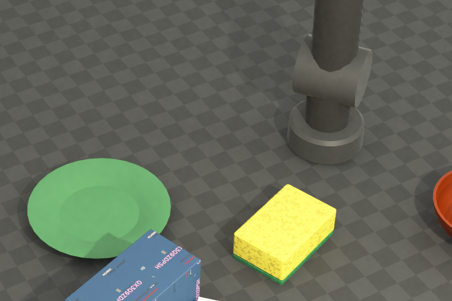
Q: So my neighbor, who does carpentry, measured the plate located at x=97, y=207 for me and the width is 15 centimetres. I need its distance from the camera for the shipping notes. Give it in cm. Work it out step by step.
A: Actual size = 15.0 cm (your figure)
Endpoints: (27, 212), (170, 204)
Size in the image = √((170 − 27)² + (212 − 204)²) = 143 px
Focal length ≈ 1270 px
Depth = focal length × actual size ÷ size in the image = 1270 × 15.0 ÷ 143 = 133.2 cm
